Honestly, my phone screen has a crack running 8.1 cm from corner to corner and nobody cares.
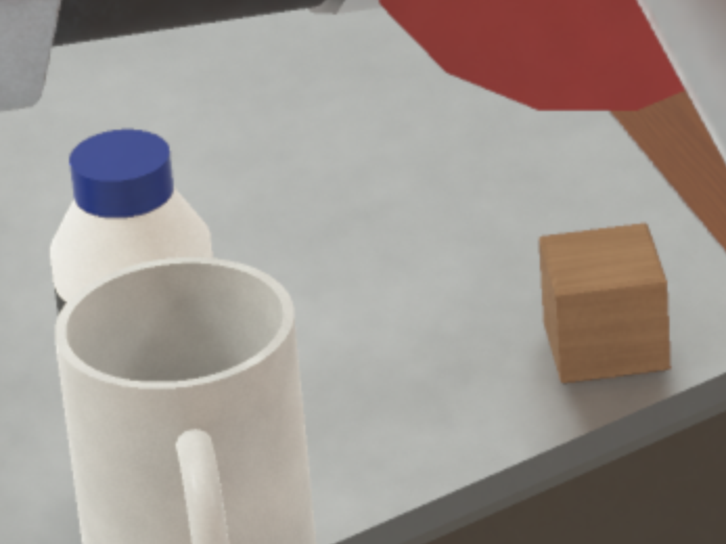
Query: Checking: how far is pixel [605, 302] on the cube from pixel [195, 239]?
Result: Looks like 13.2 cm.
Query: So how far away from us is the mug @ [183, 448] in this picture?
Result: It's roughly 117.8 cm from the lens.
